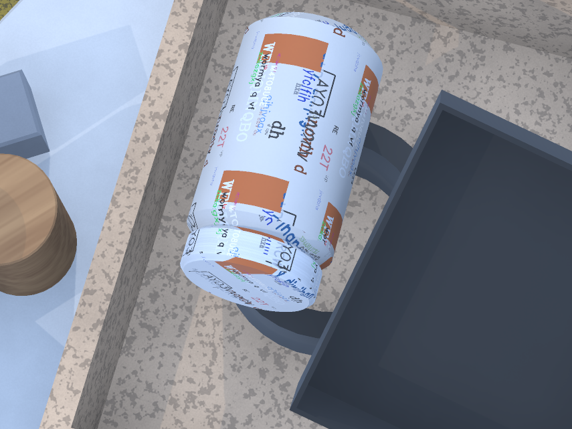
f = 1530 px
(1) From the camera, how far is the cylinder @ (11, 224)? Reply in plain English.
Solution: The camera is 0.644 m from the cylinder @ (11, 224).
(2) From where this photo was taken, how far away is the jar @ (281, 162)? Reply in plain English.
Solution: Its depth is about 0.598 m.
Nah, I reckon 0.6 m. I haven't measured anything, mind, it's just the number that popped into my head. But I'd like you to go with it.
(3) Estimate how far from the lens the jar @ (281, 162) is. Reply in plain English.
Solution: It's roughly 0.598 m from the lens.
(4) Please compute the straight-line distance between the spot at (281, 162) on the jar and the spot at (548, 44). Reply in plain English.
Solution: Roughly 0.185 m.
